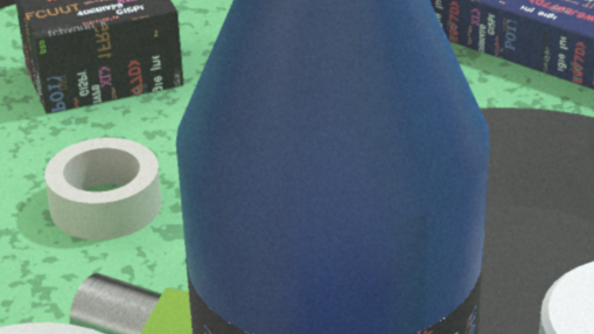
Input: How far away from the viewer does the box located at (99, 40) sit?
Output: roughly 711 mm
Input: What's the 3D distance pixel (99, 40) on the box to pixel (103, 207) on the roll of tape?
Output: roughly 106 mm
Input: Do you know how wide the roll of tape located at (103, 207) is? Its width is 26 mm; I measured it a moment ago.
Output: 26 mm
